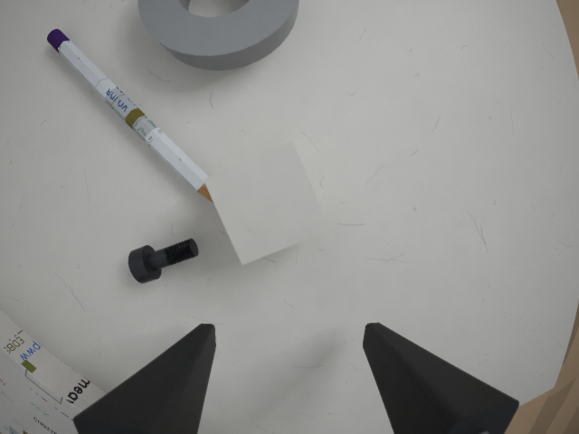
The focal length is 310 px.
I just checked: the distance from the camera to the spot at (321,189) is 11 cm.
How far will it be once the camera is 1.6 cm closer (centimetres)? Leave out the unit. 9.4
